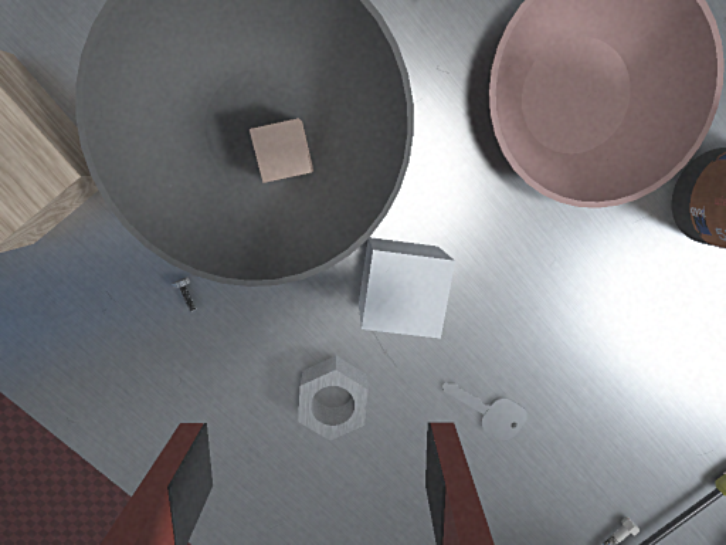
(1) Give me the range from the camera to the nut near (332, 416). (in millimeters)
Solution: 283
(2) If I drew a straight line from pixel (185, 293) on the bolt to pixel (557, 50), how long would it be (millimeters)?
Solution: 239
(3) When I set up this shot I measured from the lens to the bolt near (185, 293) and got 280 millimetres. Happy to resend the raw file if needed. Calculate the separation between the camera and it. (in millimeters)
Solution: 280
